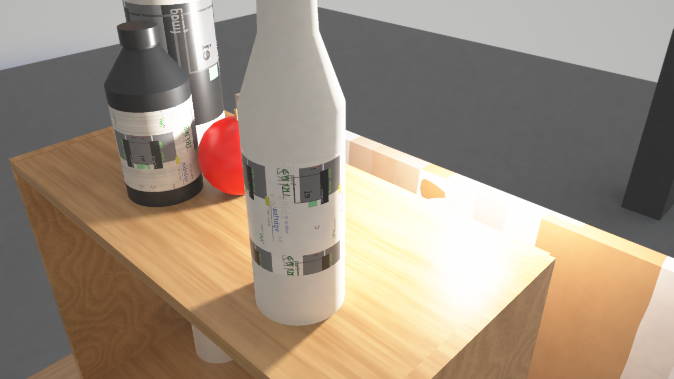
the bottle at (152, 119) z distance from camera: 0.443m
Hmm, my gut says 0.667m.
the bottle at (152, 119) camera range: 0.443m
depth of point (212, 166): 0.464m
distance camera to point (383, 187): 0.51m
